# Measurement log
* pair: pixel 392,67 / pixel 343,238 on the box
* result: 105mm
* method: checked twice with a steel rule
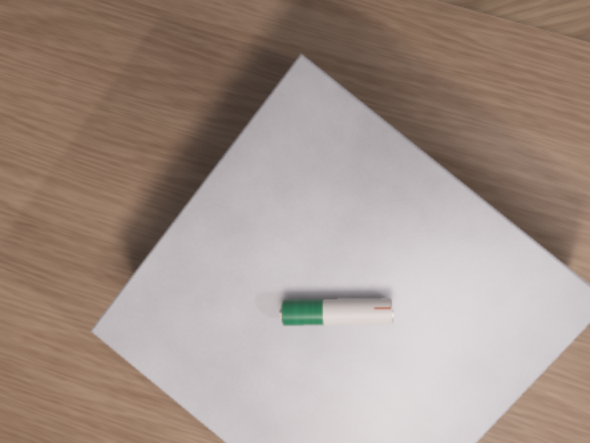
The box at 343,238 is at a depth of 302mm.
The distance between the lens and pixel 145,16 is 369mm.
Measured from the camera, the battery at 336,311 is 295mm away.
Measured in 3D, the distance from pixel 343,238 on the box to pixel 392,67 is 105mm.
